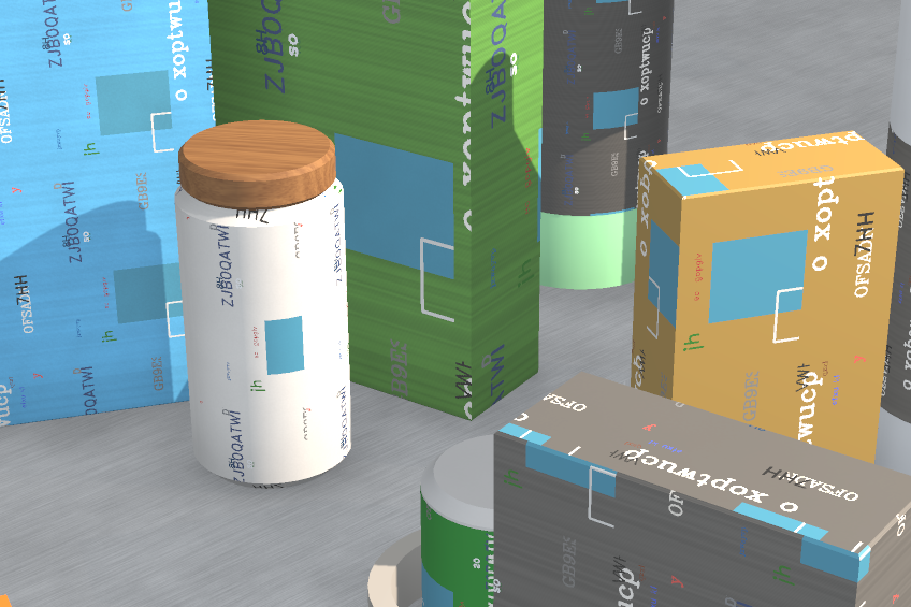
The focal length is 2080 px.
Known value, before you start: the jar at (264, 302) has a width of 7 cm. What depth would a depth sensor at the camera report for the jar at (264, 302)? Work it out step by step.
Actual size = 7.0 cm (from the question)
Edges: (183, 307), (346, 301)
Size in the image = sqrt((346 - 183)^2 + (307 - 301)^2) = 163 px
Depth = focal length * actual size / size in the image = 2080 * 7.0 / 163 = 89.3 cm
